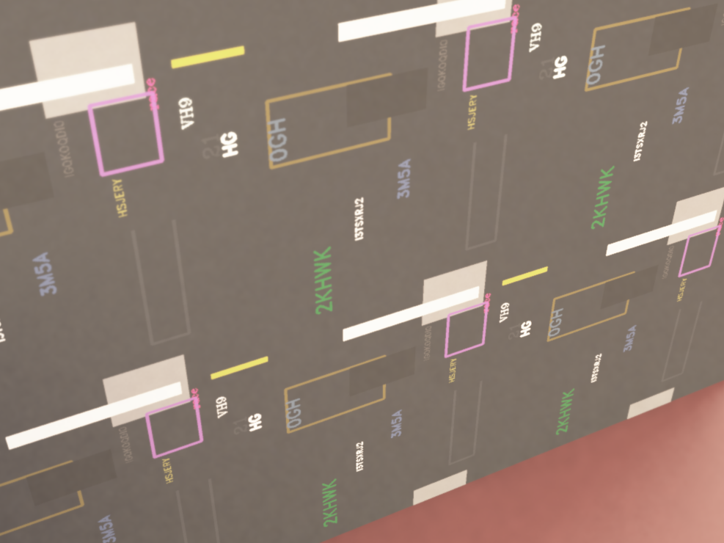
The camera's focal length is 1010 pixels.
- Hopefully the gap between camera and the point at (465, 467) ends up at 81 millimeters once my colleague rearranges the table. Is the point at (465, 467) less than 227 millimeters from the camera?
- No
